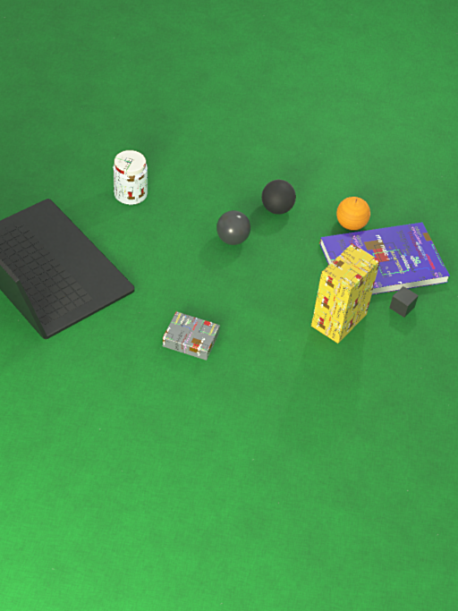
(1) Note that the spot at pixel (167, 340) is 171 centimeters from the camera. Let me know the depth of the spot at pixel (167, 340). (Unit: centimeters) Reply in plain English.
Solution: According to the information above, 171 centimeters.
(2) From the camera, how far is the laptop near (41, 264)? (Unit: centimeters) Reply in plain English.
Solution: The depth is 181 centimeters.
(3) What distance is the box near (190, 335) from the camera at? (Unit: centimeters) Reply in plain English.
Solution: The depth is 172 centimeters.
